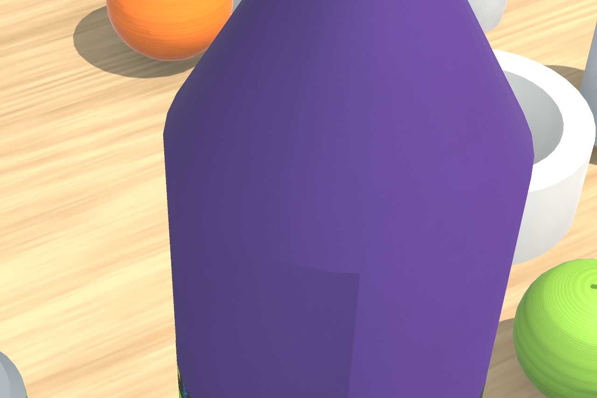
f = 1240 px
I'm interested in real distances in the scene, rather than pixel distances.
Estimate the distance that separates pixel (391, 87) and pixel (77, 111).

42.1 cm.

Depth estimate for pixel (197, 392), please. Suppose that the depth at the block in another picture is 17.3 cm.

32.7 cm.

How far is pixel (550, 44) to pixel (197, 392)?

43.7 cm.

